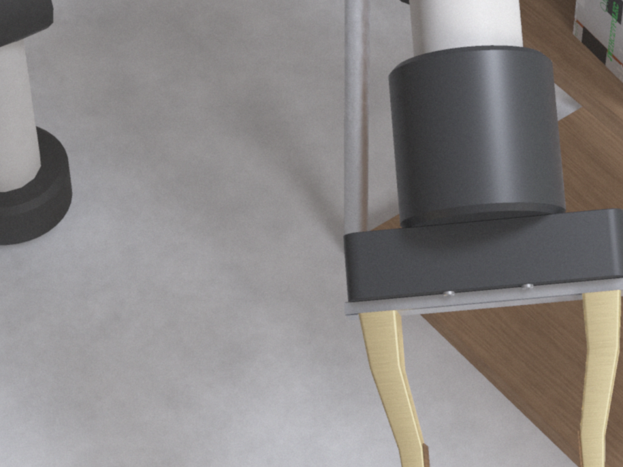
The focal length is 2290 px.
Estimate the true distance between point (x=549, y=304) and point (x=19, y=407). Approximately 328 millimeters.
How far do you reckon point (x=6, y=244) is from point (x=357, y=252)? They're about 507 millimeters apart.
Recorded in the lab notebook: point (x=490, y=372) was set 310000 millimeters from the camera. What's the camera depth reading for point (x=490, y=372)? It looks closer to 1376 millimeters, so I'd double-check that 310000 millimeters.
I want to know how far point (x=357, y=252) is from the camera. 993 millimeters or so.
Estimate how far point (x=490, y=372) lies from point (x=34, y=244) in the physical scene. Somewhere around 306 millimeters.
